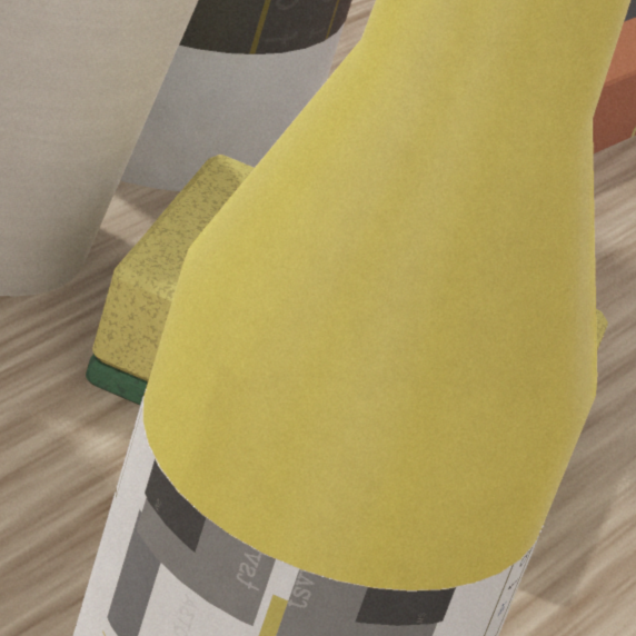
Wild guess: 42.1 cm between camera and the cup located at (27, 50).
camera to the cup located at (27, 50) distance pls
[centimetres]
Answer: 55.4 cm
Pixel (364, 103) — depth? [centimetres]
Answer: 34 cm
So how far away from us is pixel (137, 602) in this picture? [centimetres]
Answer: 37.4 cm
